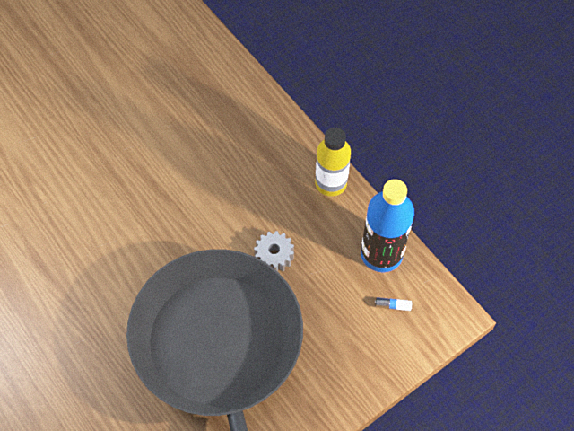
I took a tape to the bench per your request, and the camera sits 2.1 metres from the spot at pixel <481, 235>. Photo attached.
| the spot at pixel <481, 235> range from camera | 2.1 metres. |
